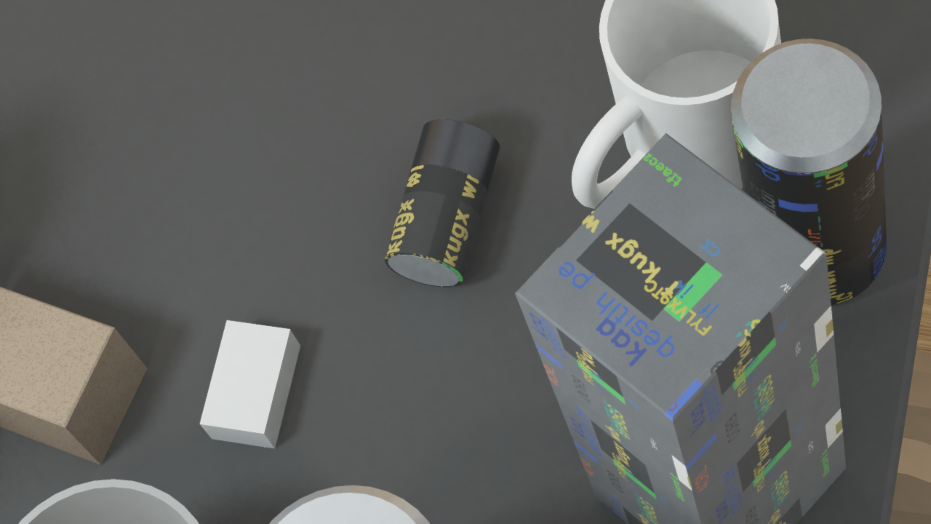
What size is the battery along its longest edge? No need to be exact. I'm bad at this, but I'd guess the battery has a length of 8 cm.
7 cm
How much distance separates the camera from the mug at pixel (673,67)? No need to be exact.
103 cm
